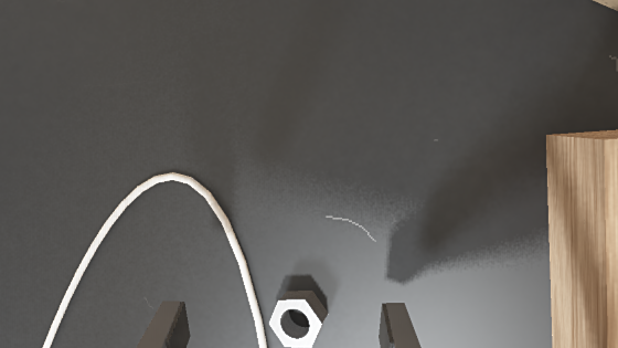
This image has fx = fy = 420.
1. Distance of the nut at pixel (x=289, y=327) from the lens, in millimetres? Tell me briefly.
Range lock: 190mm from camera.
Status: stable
Based on your figure, 190mm.
